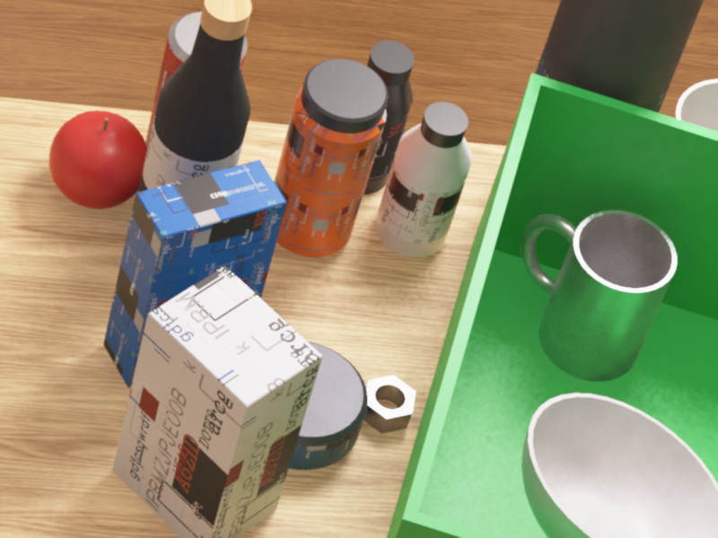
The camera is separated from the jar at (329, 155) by 202 centimetres.
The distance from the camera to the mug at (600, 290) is 201 centimetres.
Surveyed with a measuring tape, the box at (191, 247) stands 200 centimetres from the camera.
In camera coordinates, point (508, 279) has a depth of 222 centimetres.
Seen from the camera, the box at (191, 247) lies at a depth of 200 centimetres.
